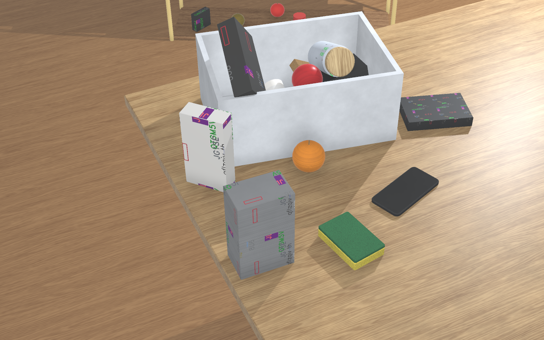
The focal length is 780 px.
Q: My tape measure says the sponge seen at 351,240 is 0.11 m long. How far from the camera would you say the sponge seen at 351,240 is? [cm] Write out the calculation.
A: Actual span: about 11.0 cm (from the question)
Endpoints: (330, 220), (372, 260)
Apparent span = sqrt((372 - 330)^2 + (260 - 220)^2) = 58 px
Distance = focal length * actual span / apparent span = 780 * 11.0 / 58 = 147.9 cm
